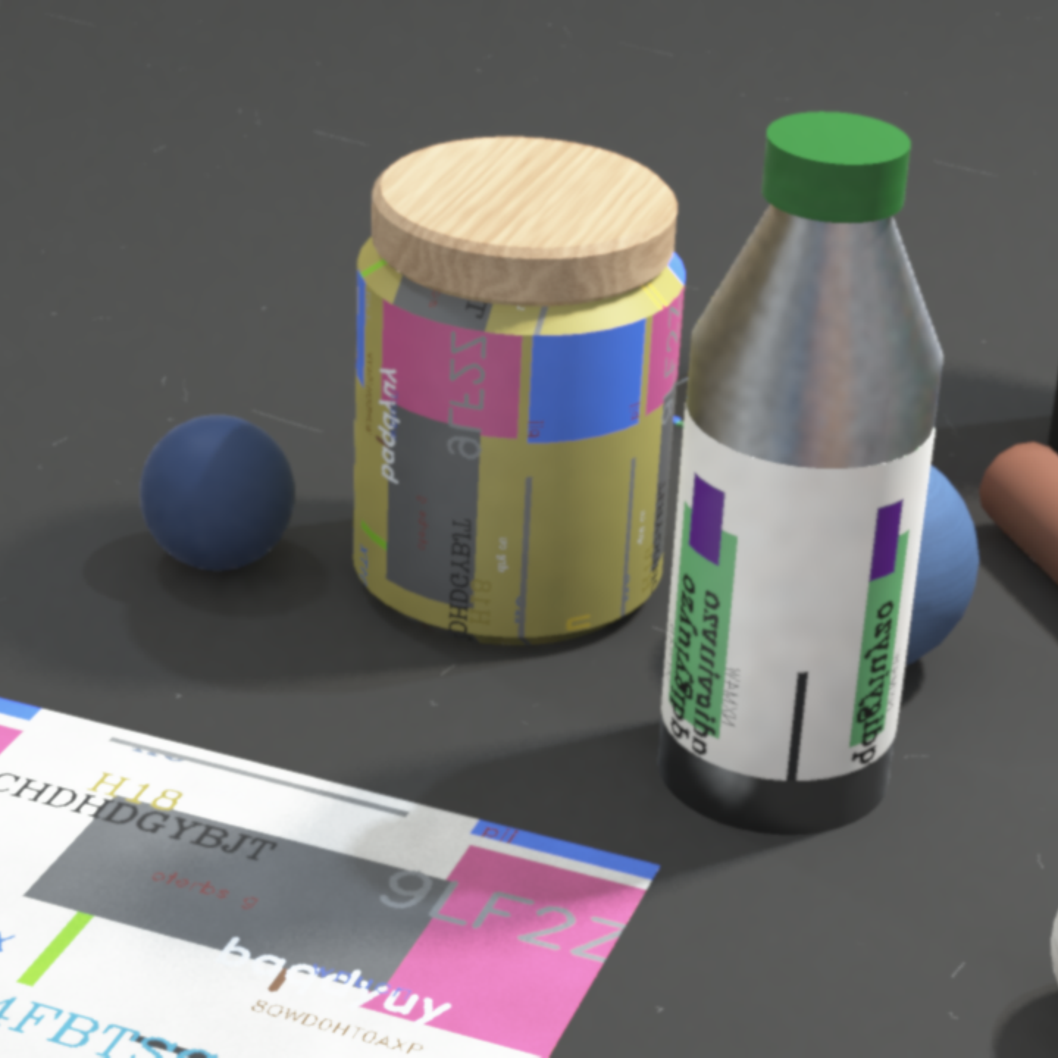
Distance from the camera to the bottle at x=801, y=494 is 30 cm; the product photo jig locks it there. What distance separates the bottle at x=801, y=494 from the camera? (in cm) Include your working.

Distance ≈ 30.0 cm, as given
So the depth is 30.0 cm.
